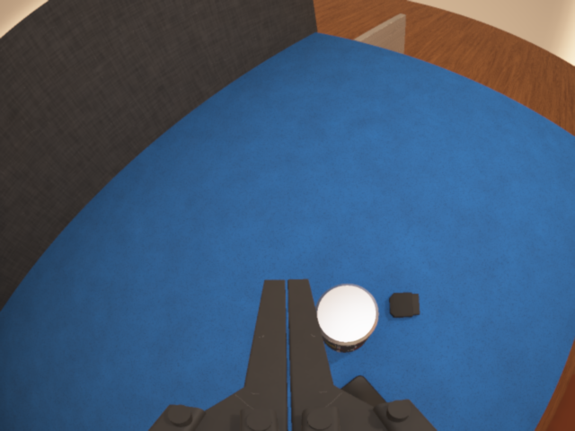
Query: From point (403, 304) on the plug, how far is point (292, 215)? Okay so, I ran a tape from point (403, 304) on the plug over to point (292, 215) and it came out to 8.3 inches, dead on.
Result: Straight line: 8.3 inches.
